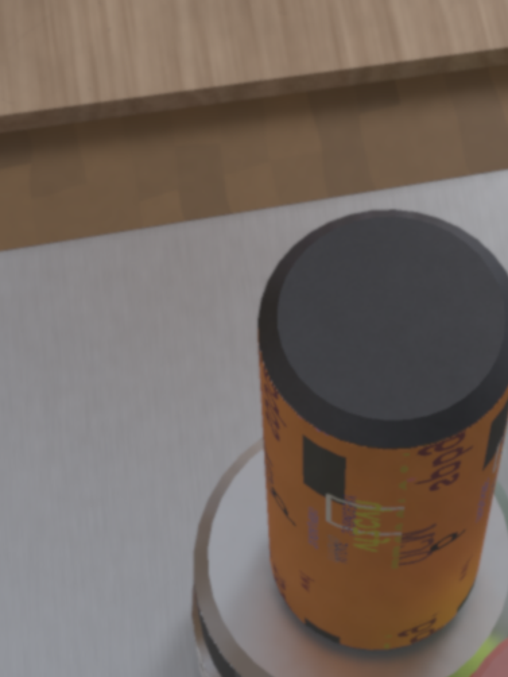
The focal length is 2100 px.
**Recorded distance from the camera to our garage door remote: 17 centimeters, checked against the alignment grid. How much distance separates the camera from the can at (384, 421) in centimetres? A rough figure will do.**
approx. 40 centimeters

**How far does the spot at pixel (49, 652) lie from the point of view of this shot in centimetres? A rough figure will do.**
approx. 60 centimeters

